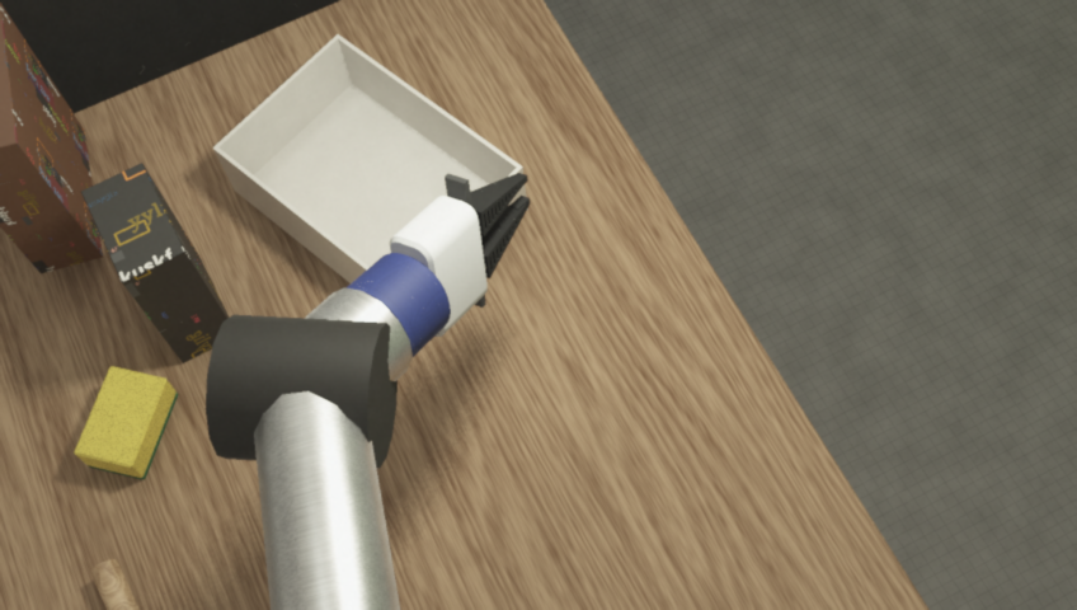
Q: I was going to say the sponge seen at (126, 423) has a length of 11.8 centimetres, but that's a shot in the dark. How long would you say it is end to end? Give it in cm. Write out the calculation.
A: Depth ≈ 122.3 cm
Opposite edges: (107, 471), (145, 374)
Apparent span = √((145 - 107)² + (471 - 374)²) = 104 px
Focal length ≈ 1330 px
Real span = depth × apparent span / focal length = 122.3 × 104 / 1330 = 9.6 cm
